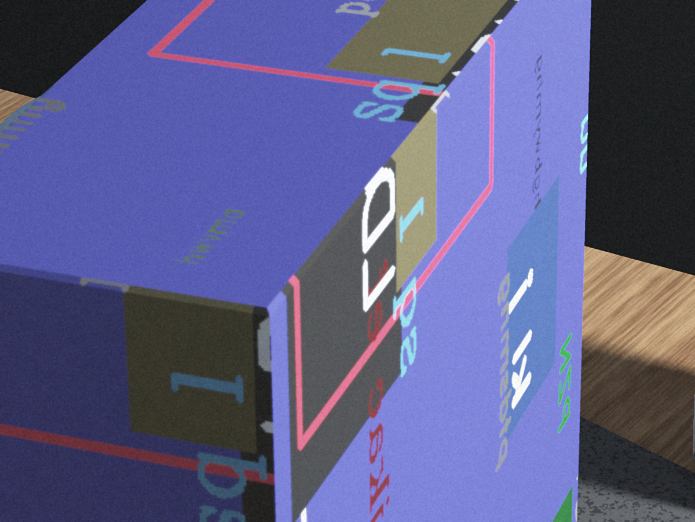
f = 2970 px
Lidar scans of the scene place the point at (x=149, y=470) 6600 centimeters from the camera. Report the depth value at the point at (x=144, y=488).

42.7 centimeters

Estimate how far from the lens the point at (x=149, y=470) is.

It looks closer to 42.5 centimeters, so I'd double-check that 6600 centimeters.

